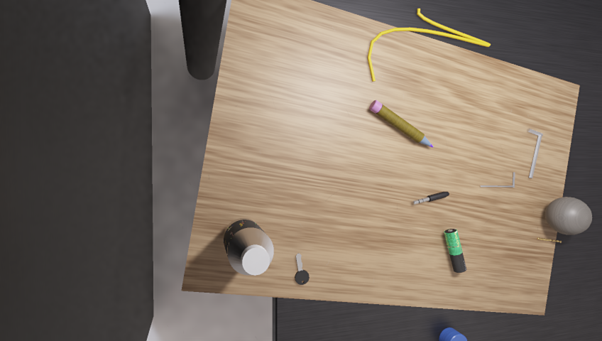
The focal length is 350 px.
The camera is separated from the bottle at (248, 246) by 392 millimeters.
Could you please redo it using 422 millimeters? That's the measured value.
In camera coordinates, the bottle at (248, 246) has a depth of 422 millimeters.
